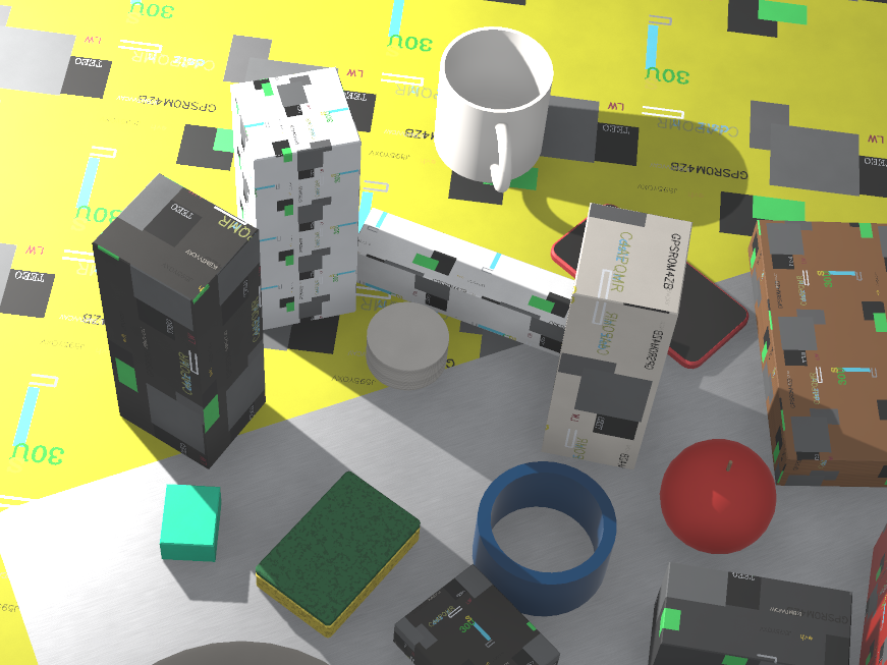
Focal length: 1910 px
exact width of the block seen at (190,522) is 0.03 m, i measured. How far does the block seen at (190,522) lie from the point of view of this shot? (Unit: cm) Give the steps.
Real span ≈ 3.0 cm (as stated)
Opposite edges: (162, 520), (218, 525)
Span in pixels = sqrt((218 - 162)^2 + (525 - 520)^2) = 56 px
Depth = focal length * real span / span in pixels = 1910 * 3.0 / 56 = 102.3 cm
